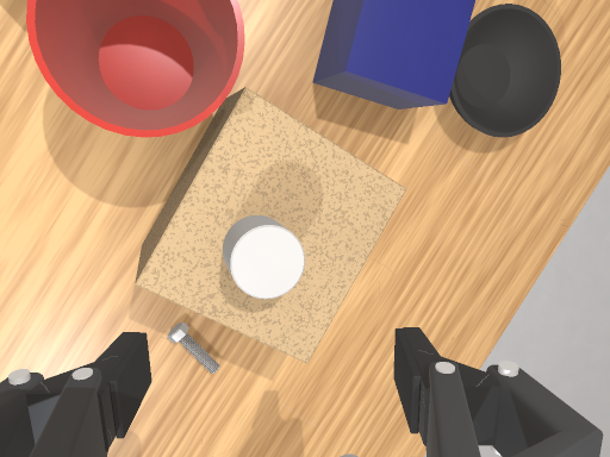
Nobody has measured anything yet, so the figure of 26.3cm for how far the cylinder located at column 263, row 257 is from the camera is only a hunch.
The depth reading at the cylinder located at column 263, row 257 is 21.8cm.
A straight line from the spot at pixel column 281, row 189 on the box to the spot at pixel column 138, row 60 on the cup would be 12.9cm long.
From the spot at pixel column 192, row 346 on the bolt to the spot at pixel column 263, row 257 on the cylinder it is 14.2cm.
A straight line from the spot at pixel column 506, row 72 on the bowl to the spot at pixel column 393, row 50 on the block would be 12.9cm long.
